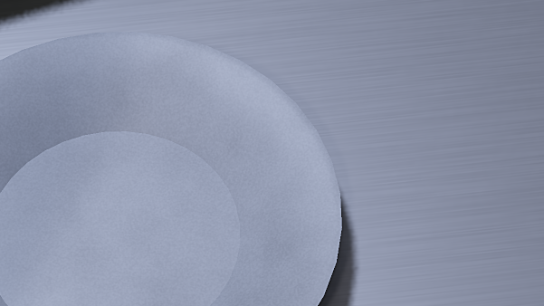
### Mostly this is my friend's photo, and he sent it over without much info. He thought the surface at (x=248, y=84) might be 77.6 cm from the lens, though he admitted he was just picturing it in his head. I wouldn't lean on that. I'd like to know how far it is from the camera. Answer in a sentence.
In camera coordinates, the surface at (x=248, y=84) has a depth of 66 cm.

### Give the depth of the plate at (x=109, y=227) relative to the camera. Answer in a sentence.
The distance from the camera to the plate at (x=109, y=227) is 64.2 cm.

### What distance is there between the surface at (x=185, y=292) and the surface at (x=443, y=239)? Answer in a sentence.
From the surface at (x=185, y=292) to the surface at (x=443, y=239) it is 8.6 cm.

